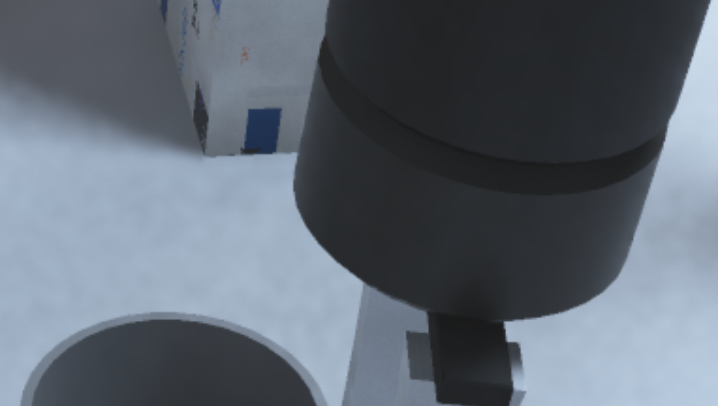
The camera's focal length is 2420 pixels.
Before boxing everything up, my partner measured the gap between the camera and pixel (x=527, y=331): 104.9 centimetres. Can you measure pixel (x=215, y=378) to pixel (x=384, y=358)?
I get 23.2 centimetres.
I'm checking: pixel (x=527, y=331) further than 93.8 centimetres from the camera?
Yes.
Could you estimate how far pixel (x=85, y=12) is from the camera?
It's 119.3 centimetres away.
